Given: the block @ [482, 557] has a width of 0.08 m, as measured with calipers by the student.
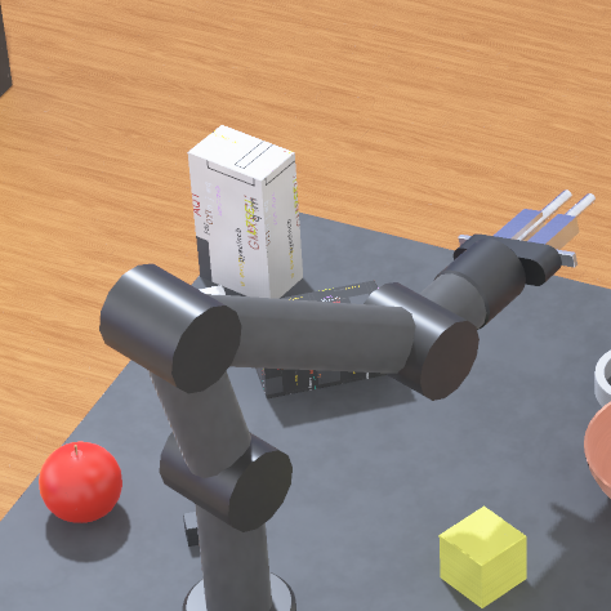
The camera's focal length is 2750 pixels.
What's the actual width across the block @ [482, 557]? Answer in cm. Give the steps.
Actual size ≈ 8.0 cm, as given
Answer: 8.0 cm
